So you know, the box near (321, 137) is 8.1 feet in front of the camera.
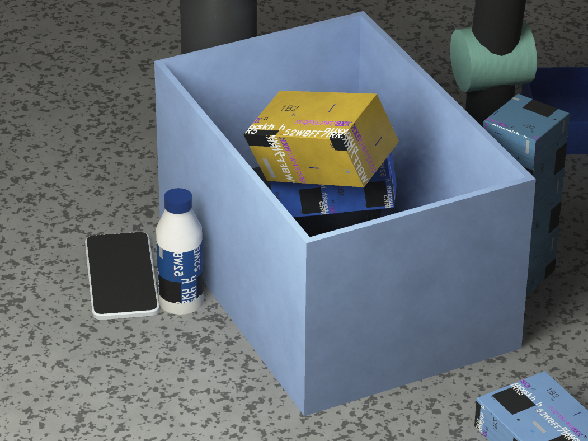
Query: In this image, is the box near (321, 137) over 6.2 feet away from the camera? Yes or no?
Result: Yes
